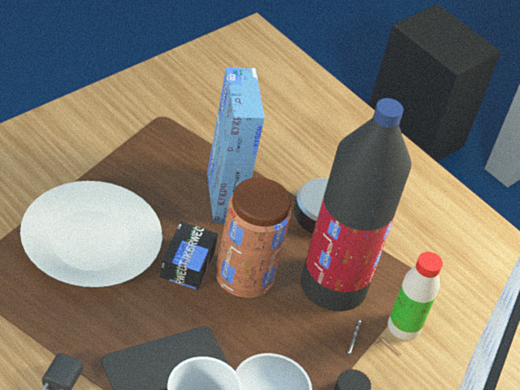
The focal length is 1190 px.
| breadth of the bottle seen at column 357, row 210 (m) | 0.08 |
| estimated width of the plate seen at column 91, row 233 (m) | 0.18 |
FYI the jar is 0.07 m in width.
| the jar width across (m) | 0.07 |
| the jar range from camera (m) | 1.36 |
